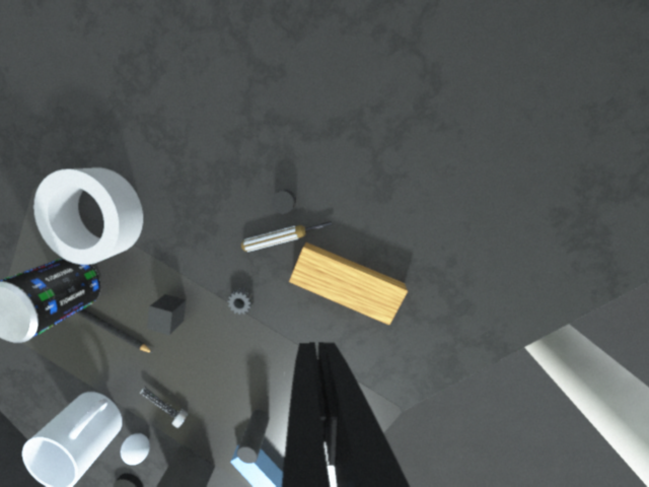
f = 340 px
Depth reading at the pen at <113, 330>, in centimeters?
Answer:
45.2
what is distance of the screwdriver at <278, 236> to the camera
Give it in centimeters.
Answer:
39.5
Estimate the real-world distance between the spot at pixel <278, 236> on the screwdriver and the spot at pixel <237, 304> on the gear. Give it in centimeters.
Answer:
10.8
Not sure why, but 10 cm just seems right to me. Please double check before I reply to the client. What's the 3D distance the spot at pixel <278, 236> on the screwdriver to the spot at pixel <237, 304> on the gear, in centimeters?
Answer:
10.8
